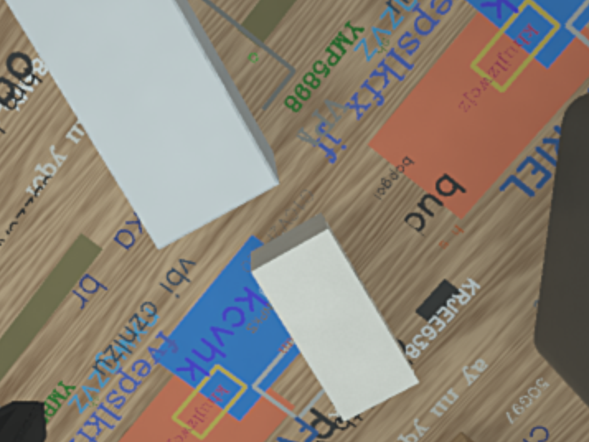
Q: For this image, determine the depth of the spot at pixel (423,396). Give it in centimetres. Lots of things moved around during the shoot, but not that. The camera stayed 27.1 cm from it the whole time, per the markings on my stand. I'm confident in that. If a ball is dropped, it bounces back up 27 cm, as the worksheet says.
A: 27.1 cm.
